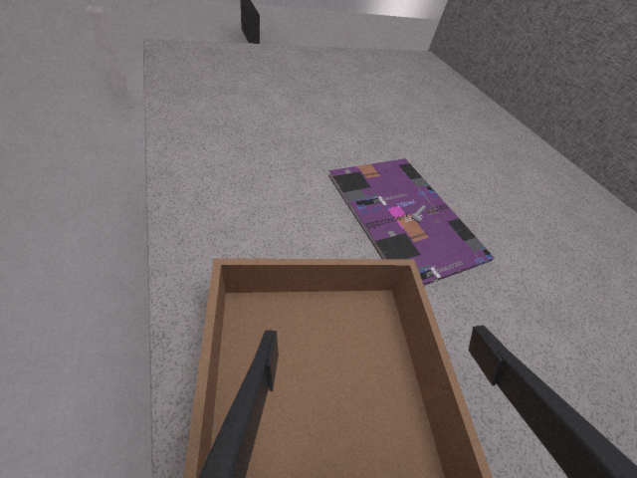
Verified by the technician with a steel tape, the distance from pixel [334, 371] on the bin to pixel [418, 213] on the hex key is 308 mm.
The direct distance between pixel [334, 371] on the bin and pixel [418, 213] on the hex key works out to 308 mm.
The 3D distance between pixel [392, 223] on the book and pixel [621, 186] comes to 605 mm.
